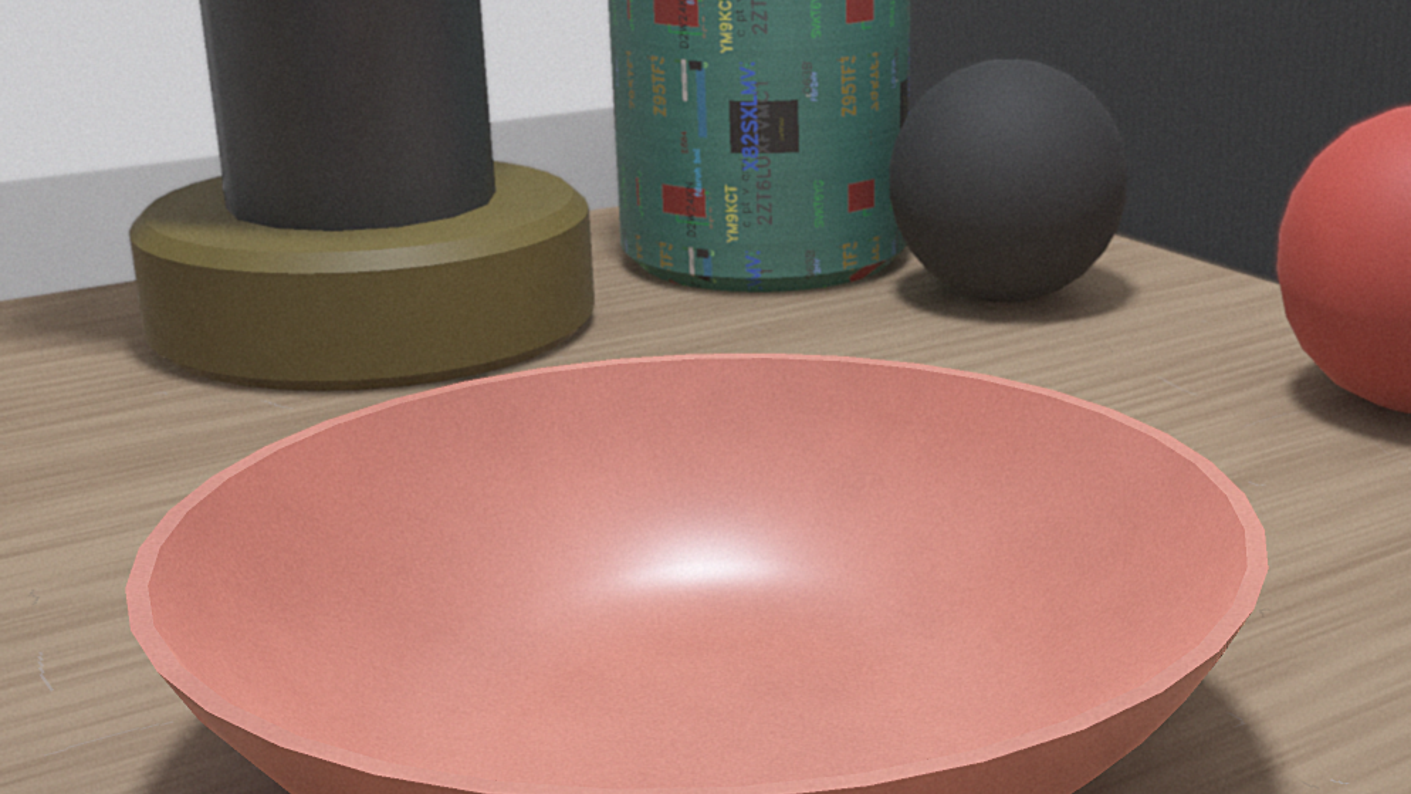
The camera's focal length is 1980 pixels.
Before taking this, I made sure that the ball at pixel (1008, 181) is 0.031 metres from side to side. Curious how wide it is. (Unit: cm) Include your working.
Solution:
Physical span = 3.1 cm (given)
Answer: 3.1 cm
